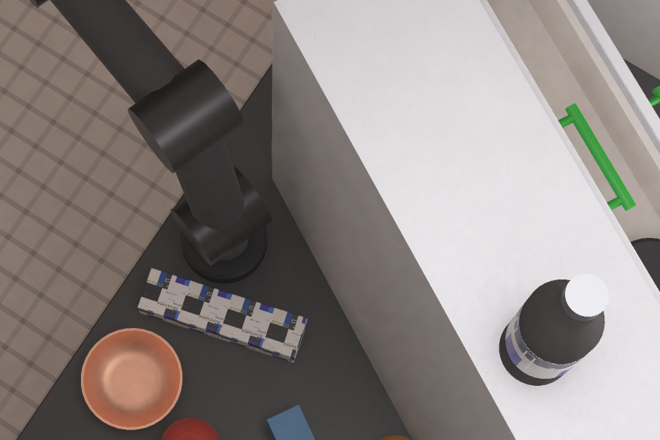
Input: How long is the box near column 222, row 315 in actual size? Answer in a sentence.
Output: It's about 0.19 meters long.
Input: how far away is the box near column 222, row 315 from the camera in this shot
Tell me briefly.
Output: 1.95 meters, roughly.
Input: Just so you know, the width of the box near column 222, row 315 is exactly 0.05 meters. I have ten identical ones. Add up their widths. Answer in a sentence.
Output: It works out to 0.5 meters.
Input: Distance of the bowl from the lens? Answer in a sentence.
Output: The depth is 1.82 meters.
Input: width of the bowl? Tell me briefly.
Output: 0.11 meters wide.
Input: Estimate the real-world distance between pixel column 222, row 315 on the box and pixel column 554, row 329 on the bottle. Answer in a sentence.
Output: It comes to 0.73 meters.
